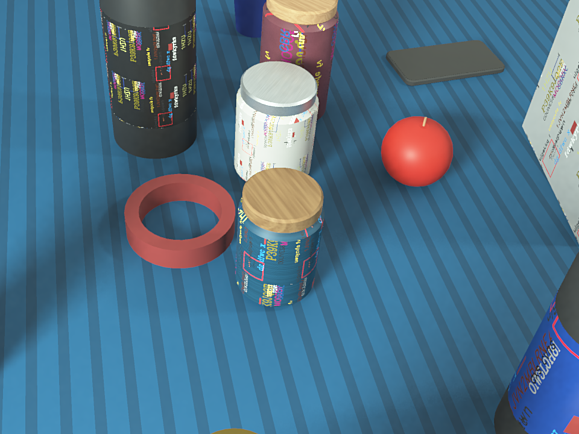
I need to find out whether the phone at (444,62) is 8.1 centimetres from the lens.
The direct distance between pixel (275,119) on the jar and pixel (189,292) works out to 17.8 centimetres.
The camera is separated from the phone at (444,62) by 94.8 centimetres.
